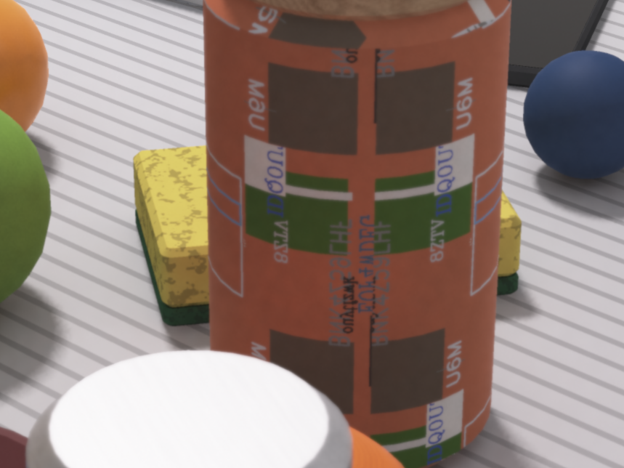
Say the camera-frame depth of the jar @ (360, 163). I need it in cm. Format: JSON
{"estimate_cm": 52}
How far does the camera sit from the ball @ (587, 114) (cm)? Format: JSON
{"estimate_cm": 70.4}
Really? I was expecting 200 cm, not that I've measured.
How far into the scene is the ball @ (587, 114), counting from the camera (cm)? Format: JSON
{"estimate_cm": 70.4}
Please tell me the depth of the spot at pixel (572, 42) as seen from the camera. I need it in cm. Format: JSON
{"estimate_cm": 81.4}
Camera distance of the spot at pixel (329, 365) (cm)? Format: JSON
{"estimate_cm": 54.8}
